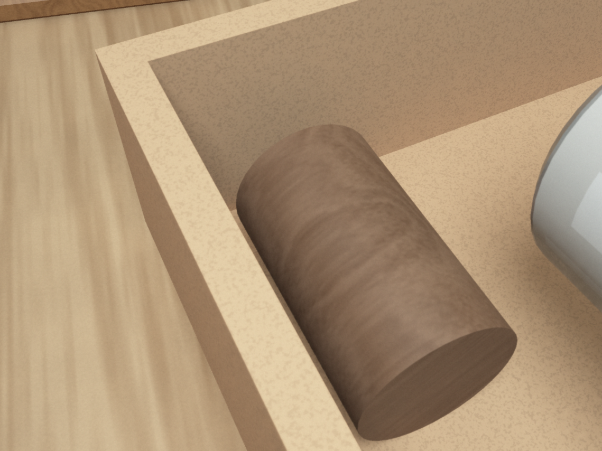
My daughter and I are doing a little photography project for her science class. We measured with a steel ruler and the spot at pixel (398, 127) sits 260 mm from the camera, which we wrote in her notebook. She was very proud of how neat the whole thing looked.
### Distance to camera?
260 mm

